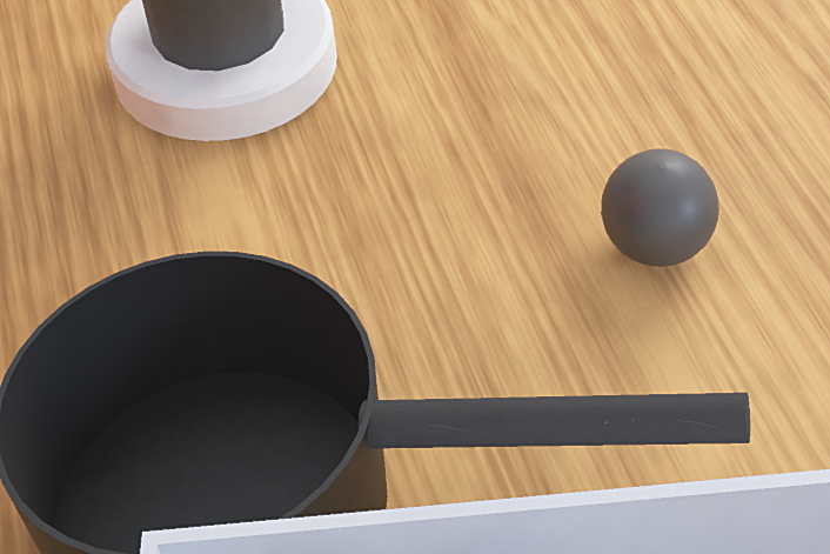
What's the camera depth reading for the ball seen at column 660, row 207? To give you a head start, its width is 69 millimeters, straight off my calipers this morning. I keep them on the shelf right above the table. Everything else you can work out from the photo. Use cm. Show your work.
Real size ≈ 6.9 cm (given)
Edge pixels: (607, 181), (711, 233)
Size in the image = √((711 - 607)² + (233 - 181)²) = 116 px
Focal length ≈ 1450 px
Distance = focal length · real size / size in the image = 1450 · 6.9 / 116 = 86.2 cm
